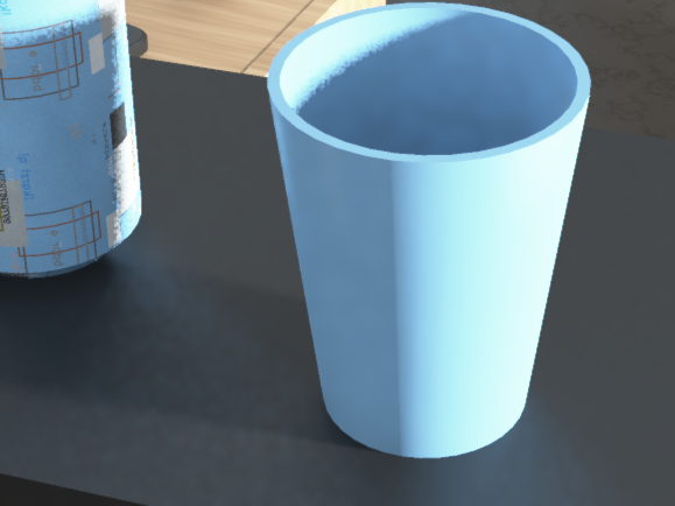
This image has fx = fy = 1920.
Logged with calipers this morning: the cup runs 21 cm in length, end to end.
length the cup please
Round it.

It's 21 cm long.

